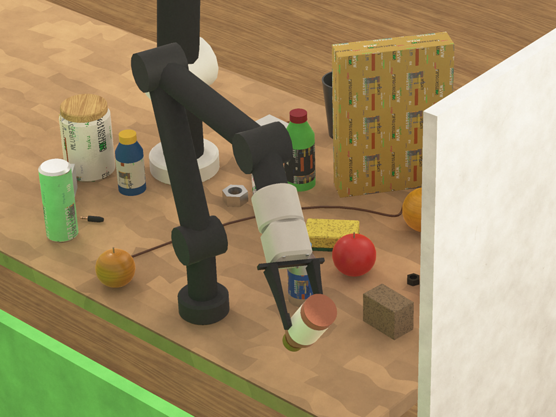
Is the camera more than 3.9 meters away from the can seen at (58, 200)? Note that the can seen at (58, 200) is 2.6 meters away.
nope
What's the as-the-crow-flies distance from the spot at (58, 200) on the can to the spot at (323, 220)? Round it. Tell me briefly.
0.4 meters
